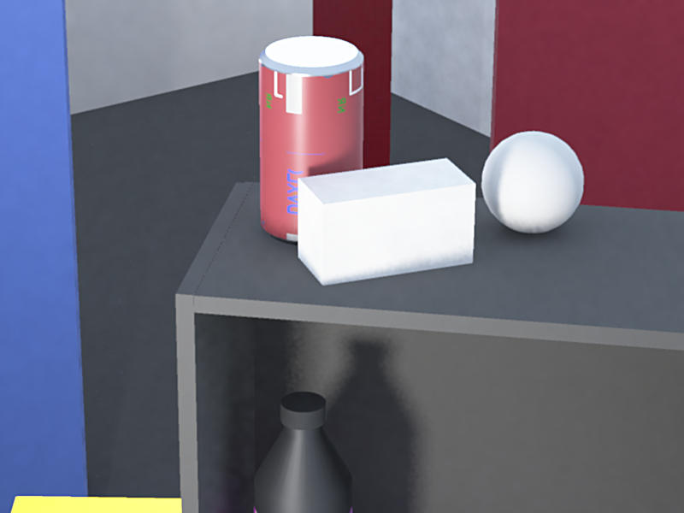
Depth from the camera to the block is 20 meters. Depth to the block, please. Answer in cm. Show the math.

20 meters can't be right, so I'll go by the picture.
True size ~ 11.1 cm
Edge pixels: (299, 233), (473, 210)
Size in the image = sqrt((473 - 299)**2 + (233 - 210)**2) = 176 px
Focal length ~ 2200 px
Depth = focal length * true size / size in the image = 2200 * 11.1 / 176 = 138.8 cm
